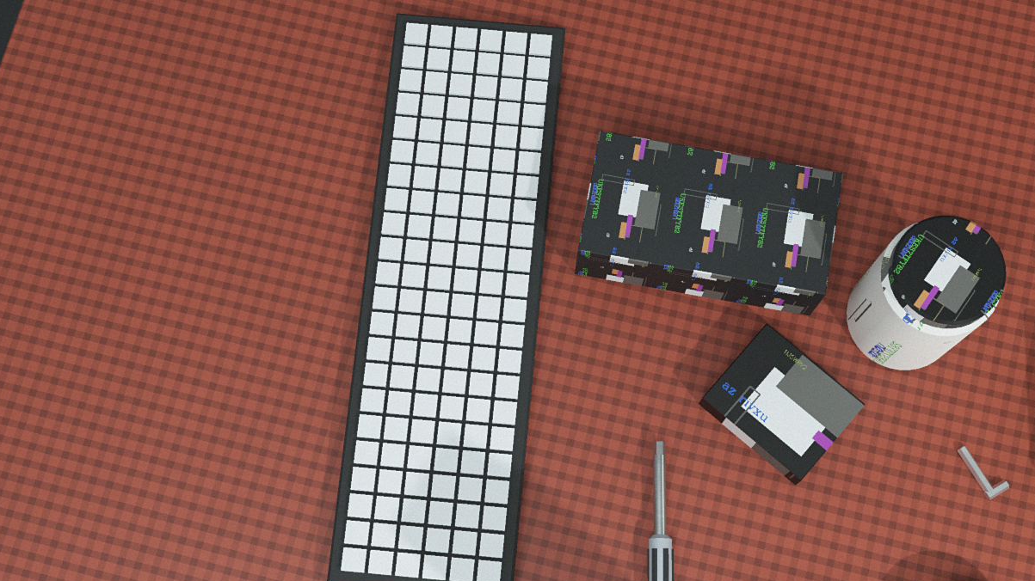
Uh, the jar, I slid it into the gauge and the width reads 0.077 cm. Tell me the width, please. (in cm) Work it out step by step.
0.077 cm can't be right, so I'll go by the picture.
Depth ~ 98.7 cm
Opposite edges: (884, 251), (967, 334)
Size in pixels = sqrt((967 - 884)**2 + (334 - 251)**2) = 117 px
Focal length ~ 1500 px
Real size = depth * size in pixels / focal length = 98.7 * 117 / 1500 = 7.7 cm
